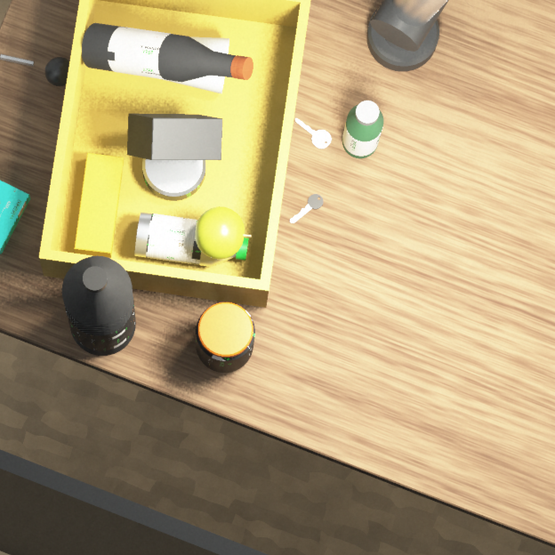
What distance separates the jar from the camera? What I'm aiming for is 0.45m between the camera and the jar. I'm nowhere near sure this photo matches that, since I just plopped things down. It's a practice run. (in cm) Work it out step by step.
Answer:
Physical size ≈ 7.4 cm
Edge pixels: (196, 337), (253, 337)
Size in pixels = 253 - 196 = 57 px
Focal length ≈ 2730 px
Depth = focal length * physical size / size in pixels = 2730 * 7.4 / 57 = 354.4 cm
